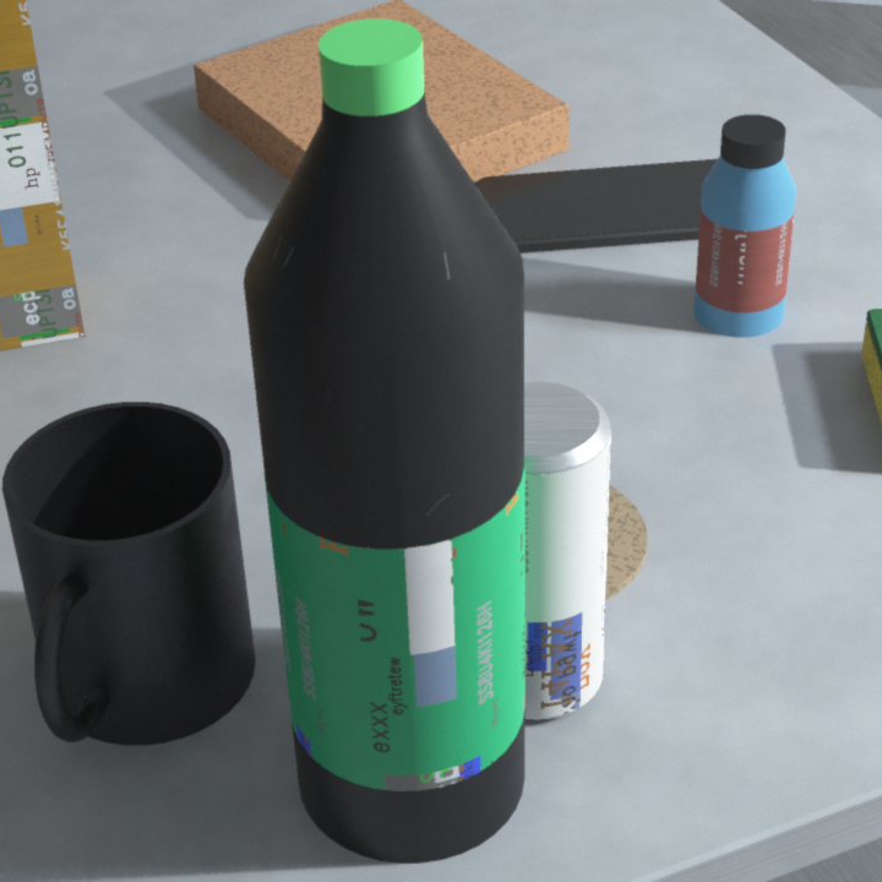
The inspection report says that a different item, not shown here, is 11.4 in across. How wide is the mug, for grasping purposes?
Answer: 3.4 in, roughly.
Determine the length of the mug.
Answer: Somewhere around 5.4 in.
